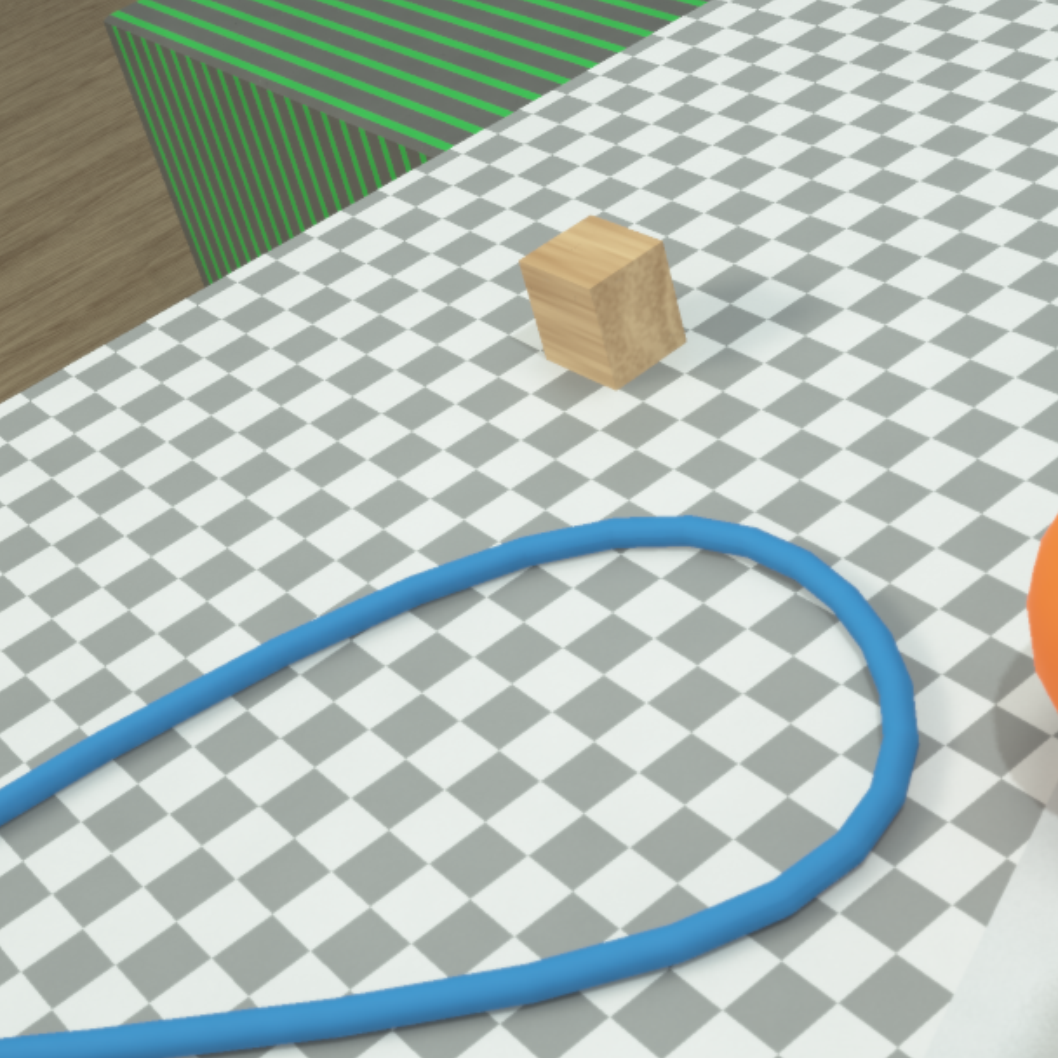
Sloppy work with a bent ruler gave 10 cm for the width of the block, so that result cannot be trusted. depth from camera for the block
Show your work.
True size ≈ 3.3 cm
Opposite edges: (537, 321), (673, 282)
Apparent size = √((673 − 537)² + (321 − 282)²) = 141 px
Focal length ≈ 2150 px
Depth = focal length × true size / apparent size = 2150 × 3.3 / 141 = 50.3 cm
